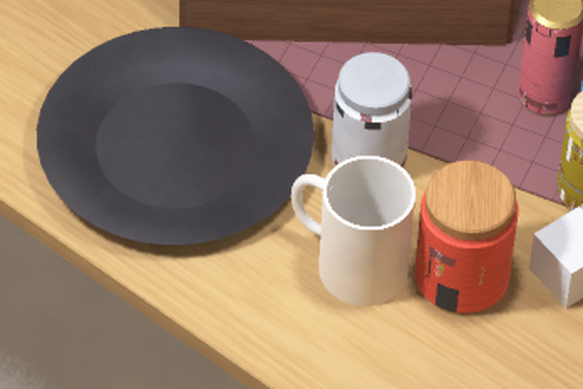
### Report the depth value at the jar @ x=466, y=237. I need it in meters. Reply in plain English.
Maybe 2.56m.

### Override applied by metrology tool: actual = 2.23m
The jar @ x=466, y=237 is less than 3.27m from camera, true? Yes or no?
Yes

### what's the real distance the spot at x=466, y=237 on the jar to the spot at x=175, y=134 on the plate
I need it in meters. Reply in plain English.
0.3m

